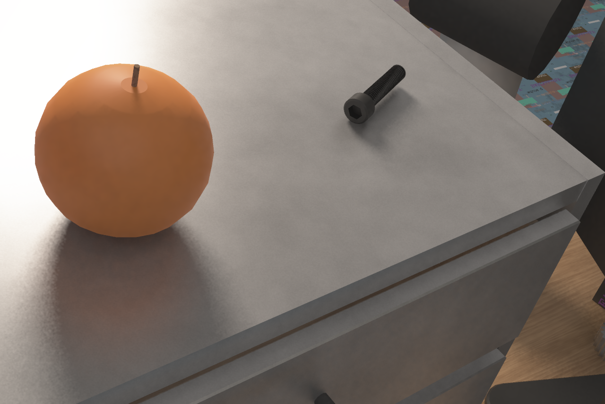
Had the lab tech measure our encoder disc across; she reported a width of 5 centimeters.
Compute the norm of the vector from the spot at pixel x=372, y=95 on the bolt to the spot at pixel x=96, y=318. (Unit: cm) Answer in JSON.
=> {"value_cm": 22.2}
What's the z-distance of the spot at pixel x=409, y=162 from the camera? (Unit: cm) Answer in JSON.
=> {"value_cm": 56}
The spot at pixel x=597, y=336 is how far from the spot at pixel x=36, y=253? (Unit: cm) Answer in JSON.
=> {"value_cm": 73}
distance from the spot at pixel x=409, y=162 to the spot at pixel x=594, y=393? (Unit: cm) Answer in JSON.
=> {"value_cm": 51.9}
